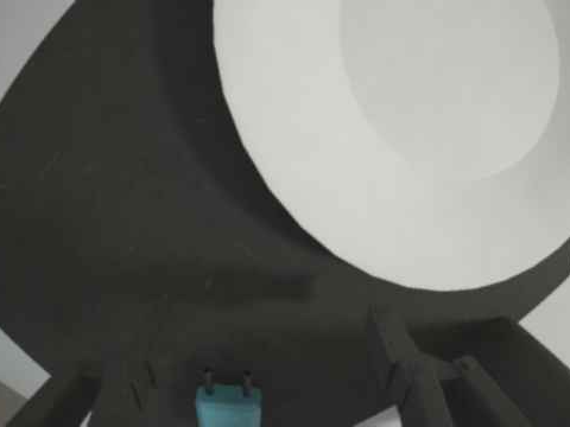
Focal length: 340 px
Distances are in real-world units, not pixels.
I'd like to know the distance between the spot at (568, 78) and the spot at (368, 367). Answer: 17.2 centimeters
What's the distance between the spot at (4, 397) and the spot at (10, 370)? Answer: 2.7 centimeters
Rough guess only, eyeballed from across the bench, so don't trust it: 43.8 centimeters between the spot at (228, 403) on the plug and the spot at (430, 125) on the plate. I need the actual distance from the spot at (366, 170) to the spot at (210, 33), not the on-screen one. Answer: 7.3 centimeters
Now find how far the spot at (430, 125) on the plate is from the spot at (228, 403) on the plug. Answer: 15.4 centimeters
